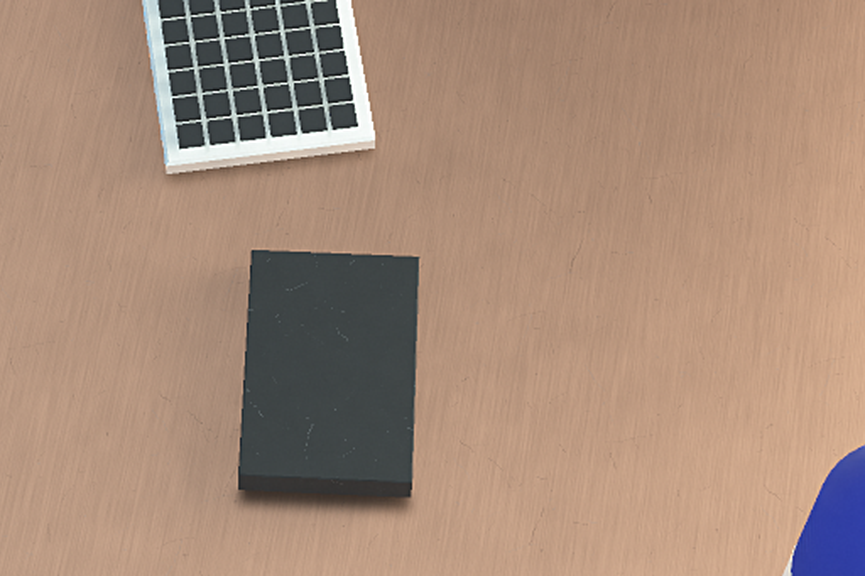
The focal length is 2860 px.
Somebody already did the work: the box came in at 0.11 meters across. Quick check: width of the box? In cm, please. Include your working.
Actual size ≈ 11.0 cm (as stated)
There's nothing to calculate: the width is 11.0 cm.
